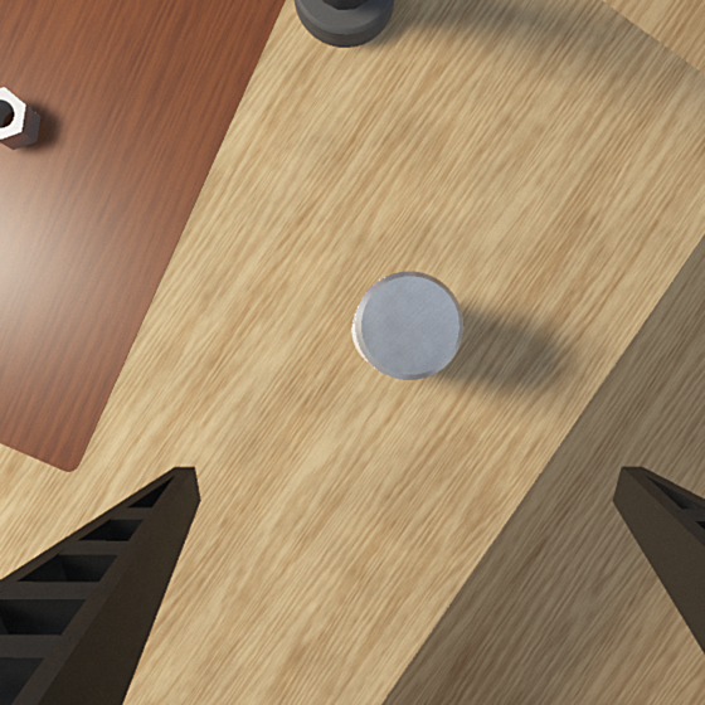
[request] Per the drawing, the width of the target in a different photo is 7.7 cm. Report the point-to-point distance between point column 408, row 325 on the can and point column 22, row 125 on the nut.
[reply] Approximately 36.7 cm.
